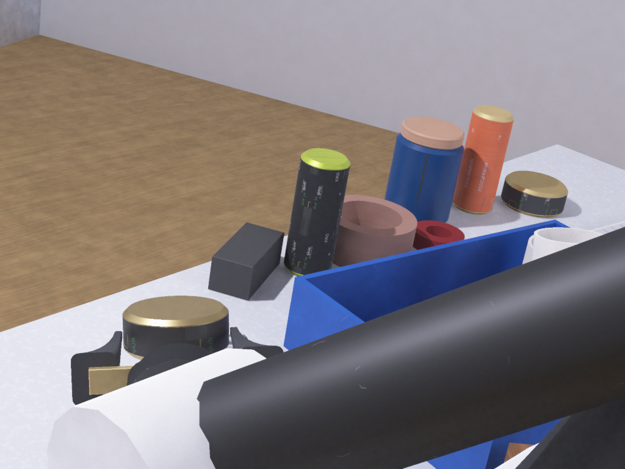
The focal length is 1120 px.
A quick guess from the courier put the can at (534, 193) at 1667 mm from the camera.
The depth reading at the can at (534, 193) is 1468 mm.
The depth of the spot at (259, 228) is 1221 mm.
